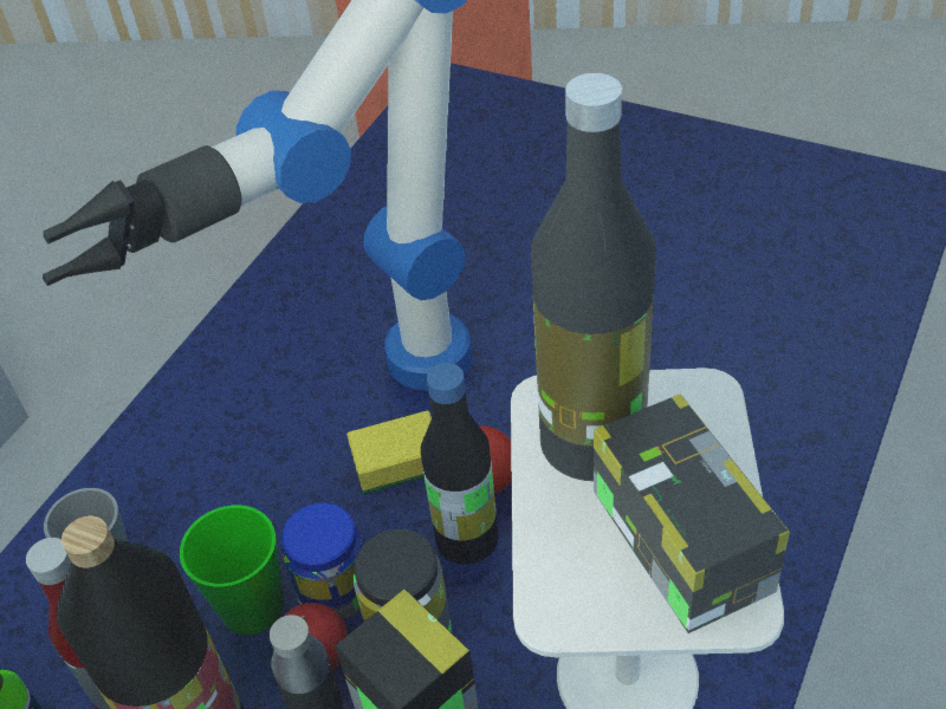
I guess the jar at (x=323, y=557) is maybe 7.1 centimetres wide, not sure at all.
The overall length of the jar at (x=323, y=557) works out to 8.7 centimetres.
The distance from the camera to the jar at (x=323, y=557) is 100.3 centimetres.
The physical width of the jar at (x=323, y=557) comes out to 6 centimetres.
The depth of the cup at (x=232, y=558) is 107.6 centimetres.
